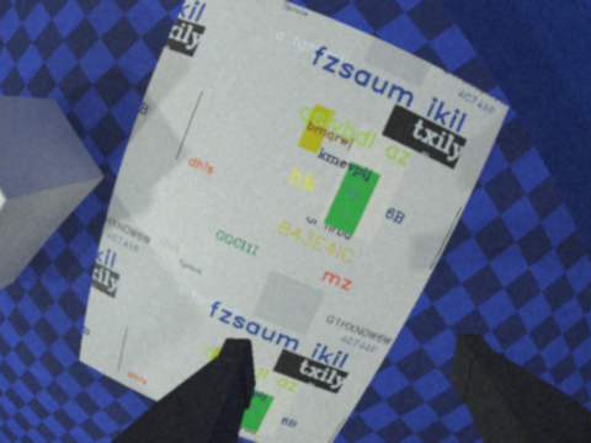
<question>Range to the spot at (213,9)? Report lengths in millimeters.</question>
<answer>around 213 mm</answer>
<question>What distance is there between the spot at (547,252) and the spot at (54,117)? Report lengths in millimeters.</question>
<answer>around 341 mm</answer>
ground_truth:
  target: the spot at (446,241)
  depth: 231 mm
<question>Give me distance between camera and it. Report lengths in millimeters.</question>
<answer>231 mm</answer>
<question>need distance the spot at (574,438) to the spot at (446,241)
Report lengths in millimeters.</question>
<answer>around 172 mm</answer>
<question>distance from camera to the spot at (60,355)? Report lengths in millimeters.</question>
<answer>around 276 mm</answer>
